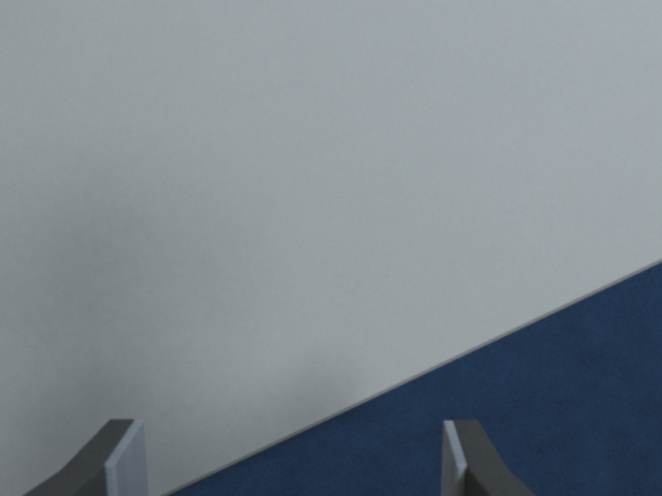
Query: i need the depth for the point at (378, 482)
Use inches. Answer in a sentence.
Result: Along the camera's viewing axis, the point at (378, 482) is 50 inches out.
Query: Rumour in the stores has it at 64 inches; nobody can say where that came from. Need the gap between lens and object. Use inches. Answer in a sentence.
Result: The distance from the camera to the point at (378, 482) is 50 inches.
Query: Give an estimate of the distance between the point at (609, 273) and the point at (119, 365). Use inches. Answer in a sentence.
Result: Measured in 3D, the distance from the point at (609, 273) to the point at (119, 365) is 6.6 inches.
